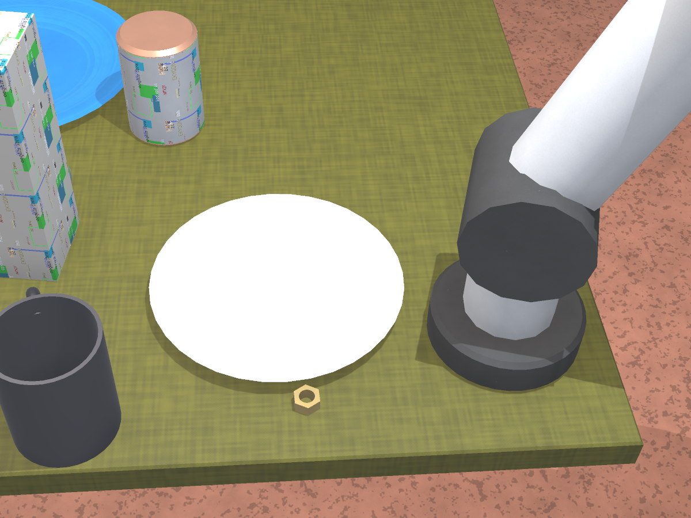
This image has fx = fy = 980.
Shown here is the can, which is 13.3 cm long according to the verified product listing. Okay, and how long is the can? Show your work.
True size = 13.3 cm (from the question)
So the length is 13.3 cm.
